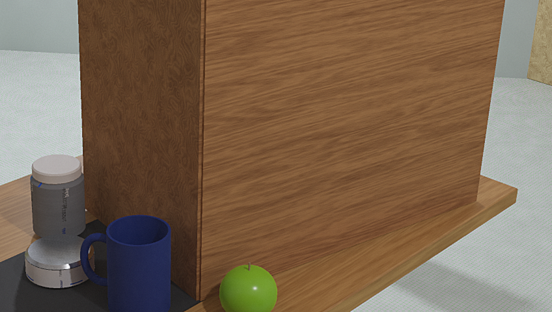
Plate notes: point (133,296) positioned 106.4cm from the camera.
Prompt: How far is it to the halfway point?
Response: 53.2cm

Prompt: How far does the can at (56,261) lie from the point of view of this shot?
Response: 111.9cm

